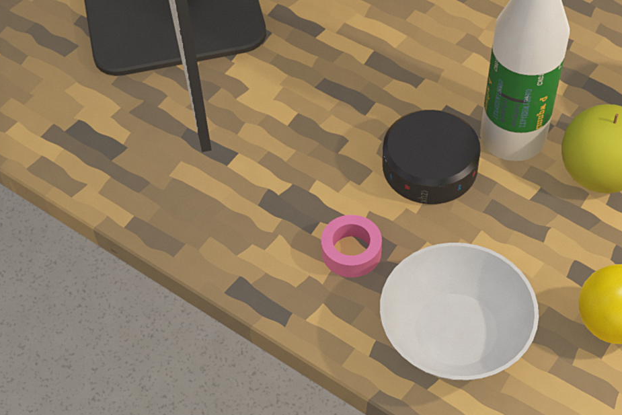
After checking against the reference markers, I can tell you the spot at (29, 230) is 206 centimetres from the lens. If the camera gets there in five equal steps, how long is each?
41.2 centimetres.
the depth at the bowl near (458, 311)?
Around 90.8 centimetres.
